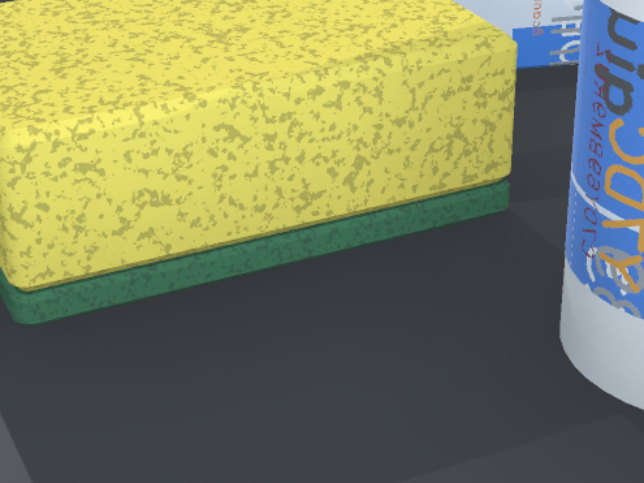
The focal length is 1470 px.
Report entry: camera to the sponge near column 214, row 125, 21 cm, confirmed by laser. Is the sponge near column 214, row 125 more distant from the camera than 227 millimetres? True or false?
False.
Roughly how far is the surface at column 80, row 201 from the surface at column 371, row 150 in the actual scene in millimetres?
46
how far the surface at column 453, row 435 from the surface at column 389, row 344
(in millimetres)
22
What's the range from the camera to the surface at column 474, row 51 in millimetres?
225
